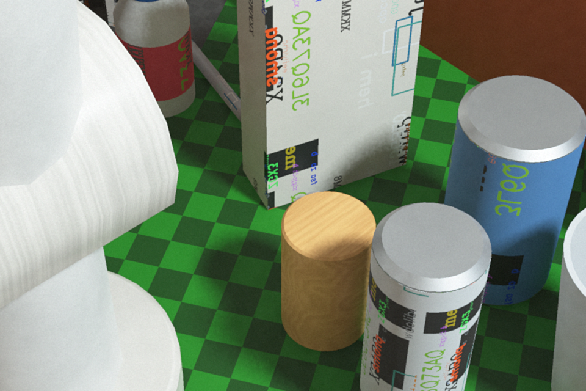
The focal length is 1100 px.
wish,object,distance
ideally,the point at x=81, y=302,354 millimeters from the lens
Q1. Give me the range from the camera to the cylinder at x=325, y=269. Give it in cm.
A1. Depth: 56 cm.

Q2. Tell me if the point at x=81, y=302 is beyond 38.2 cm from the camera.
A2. Yes

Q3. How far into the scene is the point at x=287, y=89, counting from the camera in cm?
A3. The depth is 62.2 cm.

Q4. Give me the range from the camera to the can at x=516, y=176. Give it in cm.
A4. Around 55.5 cm.

